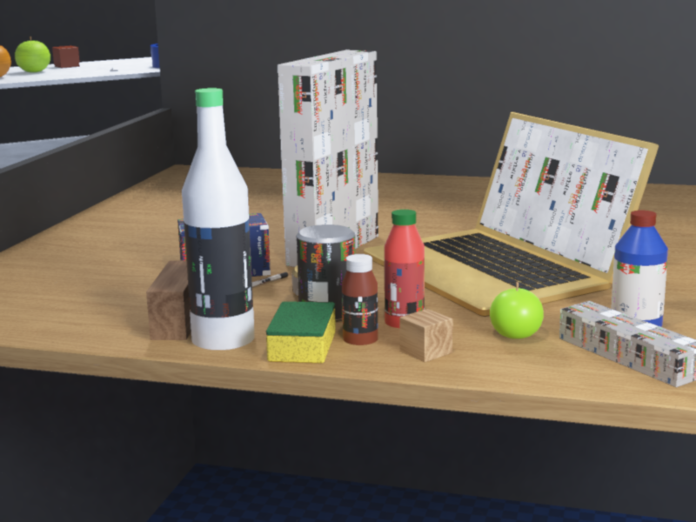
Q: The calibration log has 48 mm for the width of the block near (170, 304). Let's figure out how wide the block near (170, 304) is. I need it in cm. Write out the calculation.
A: Real span = 4.8 cm (from the question)
So the width is 4.8 cm.
